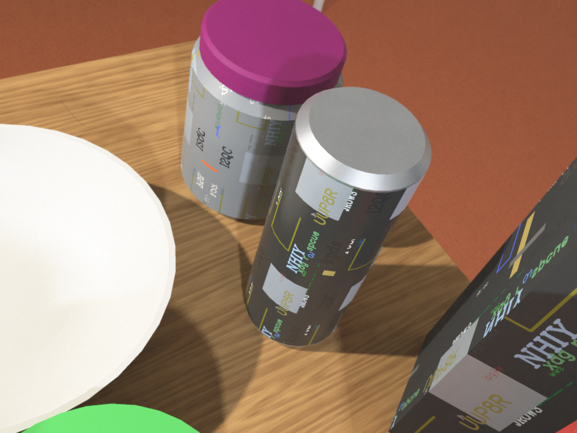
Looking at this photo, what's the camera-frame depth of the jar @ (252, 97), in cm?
I'd say 28.3 centimetres.
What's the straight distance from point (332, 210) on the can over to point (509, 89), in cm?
Straight line: 174.1 centimetres.
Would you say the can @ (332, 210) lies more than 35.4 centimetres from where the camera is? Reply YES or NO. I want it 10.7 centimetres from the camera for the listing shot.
NO
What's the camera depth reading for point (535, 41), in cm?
About 199.6 centimetres from the camera.
